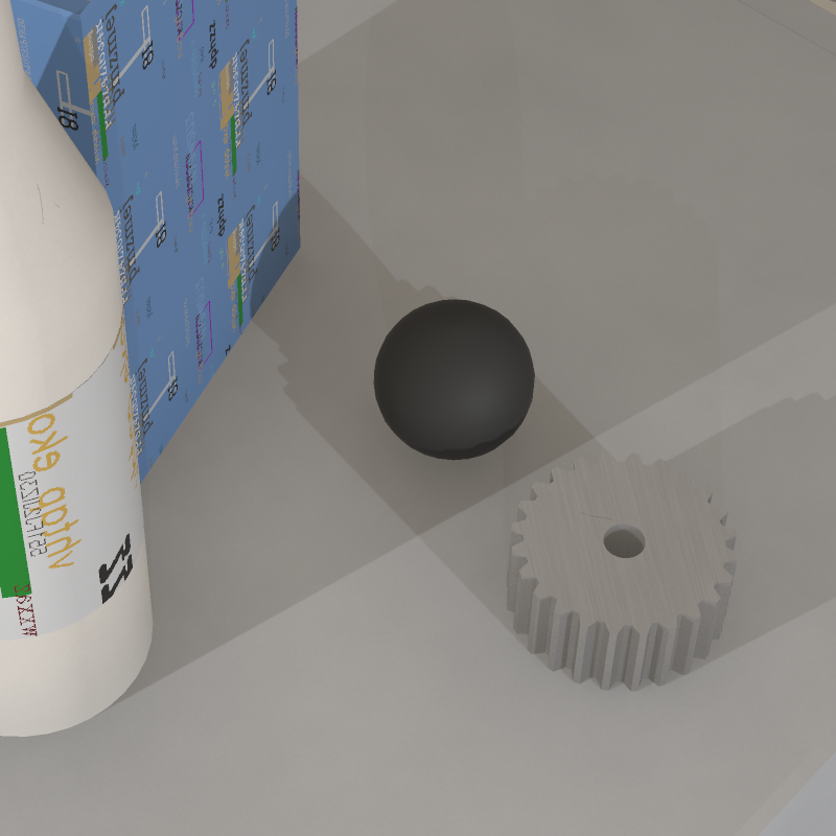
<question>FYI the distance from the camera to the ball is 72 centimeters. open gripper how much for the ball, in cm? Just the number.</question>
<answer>5</answer>
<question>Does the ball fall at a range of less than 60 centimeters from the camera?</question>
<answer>nope</answer>
